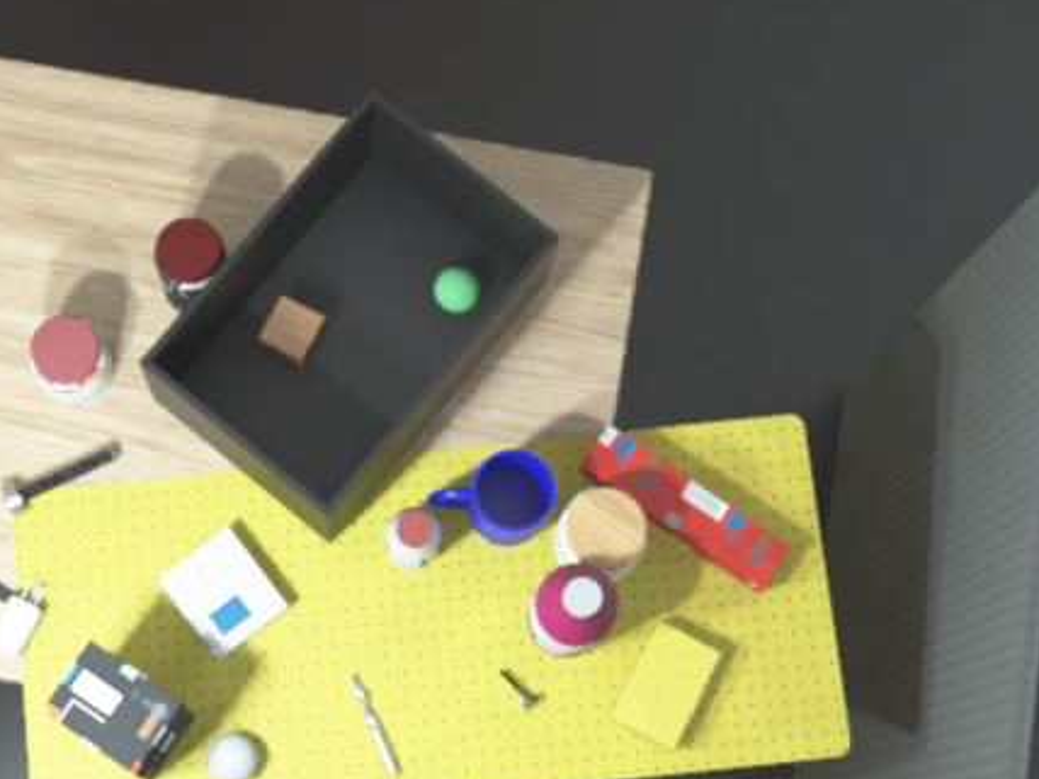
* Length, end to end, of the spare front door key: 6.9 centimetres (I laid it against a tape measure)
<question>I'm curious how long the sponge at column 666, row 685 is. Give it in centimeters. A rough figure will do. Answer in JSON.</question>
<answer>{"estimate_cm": 9}</answer>
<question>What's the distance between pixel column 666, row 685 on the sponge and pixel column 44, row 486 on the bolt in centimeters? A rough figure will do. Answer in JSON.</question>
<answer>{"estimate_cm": 56}</answer>
